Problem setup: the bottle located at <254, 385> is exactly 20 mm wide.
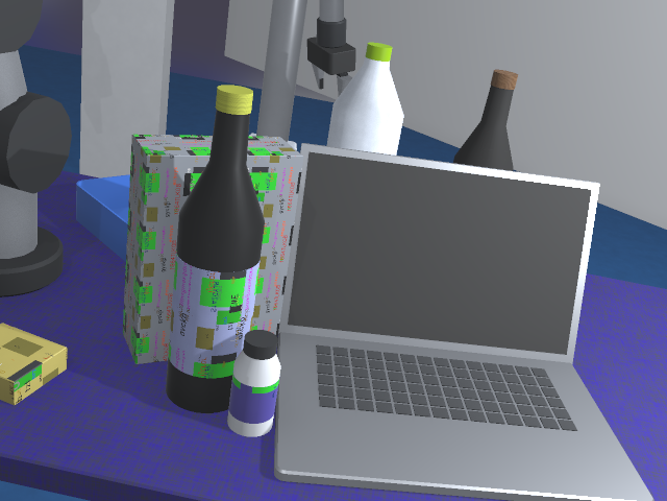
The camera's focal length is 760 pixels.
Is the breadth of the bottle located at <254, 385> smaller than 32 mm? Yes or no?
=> Yes
